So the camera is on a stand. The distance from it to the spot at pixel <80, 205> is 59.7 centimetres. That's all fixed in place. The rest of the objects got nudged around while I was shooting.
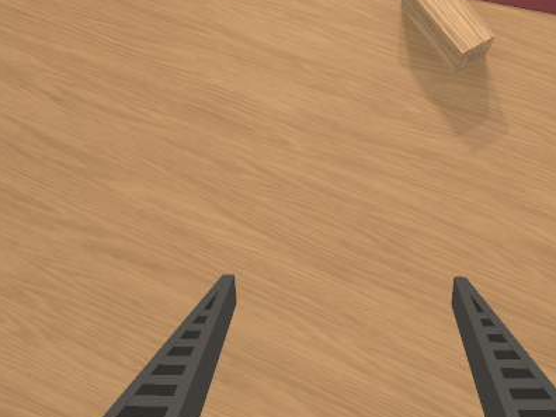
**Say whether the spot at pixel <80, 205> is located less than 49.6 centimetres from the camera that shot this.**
no

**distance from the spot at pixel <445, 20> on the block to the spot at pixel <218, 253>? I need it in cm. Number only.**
39.1

